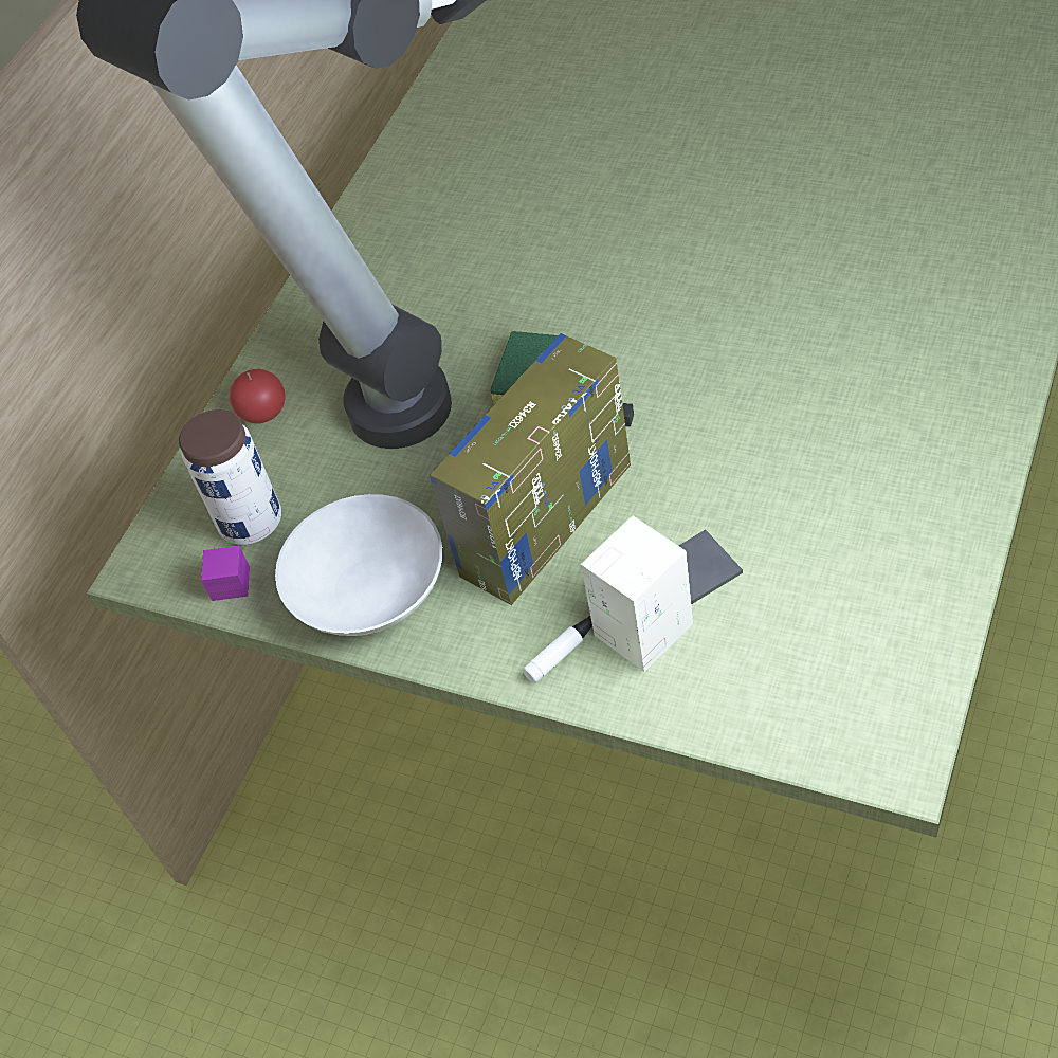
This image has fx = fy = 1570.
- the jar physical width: 7 cm
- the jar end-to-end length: 15 cm
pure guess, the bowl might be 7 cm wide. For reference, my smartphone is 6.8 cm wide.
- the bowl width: 17 cm
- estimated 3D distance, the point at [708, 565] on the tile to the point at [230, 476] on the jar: 49 cm
